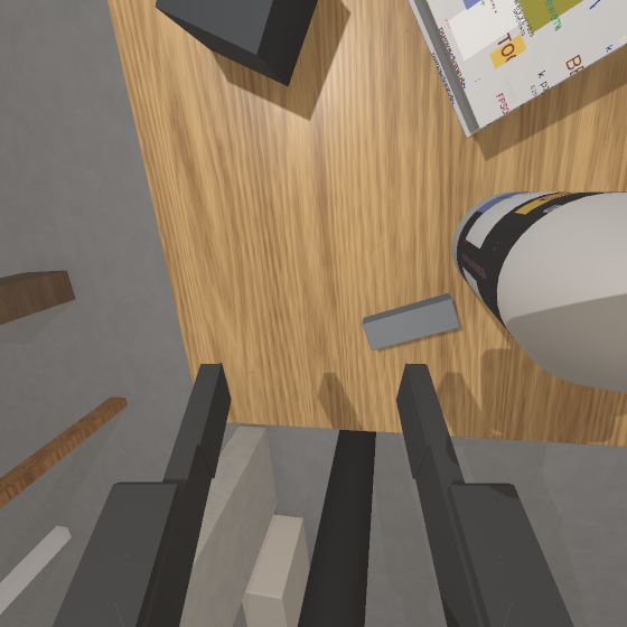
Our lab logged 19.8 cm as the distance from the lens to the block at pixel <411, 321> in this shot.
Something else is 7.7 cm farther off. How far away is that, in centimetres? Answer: 27.5 cm
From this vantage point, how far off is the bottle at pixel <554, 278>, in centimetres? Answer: 8.5 cm
